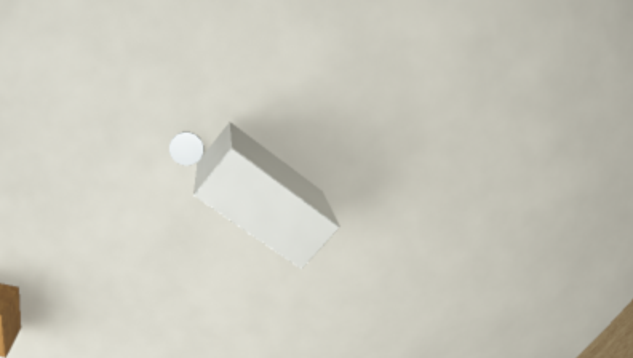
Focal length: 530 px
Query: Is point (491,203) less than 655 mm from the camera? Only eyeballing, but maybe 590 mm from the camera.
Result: yes
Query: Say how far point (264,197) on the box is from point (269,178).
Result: 13 mm
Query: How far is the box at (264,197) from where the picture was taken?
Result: 329 mm
